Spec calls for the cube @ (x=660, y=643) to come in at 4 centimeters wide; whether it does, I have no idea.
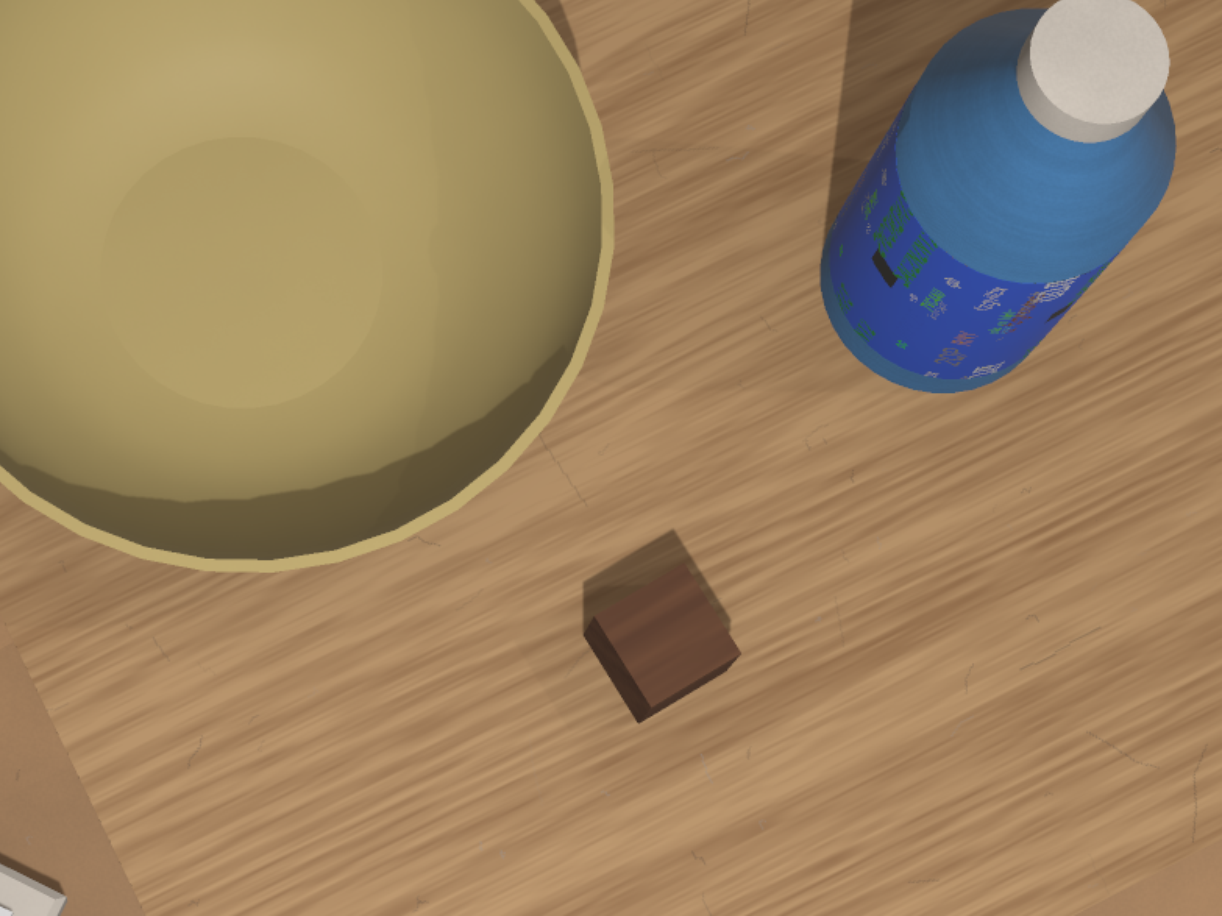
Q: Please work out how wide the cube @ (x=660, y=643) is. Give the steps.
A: Distance from the camera ≈ 91.0 cm
Endpoints: (609, 675), (713, 610)
Apparent size = √((713 − 609)² + (675 − 610)²) = 123 px
Focal length ≈ 3710 px
Physical size = distance from the camera × apparent size ÷ focal length = 91.0 × 123 ÷ 3710 = 3.0 cm
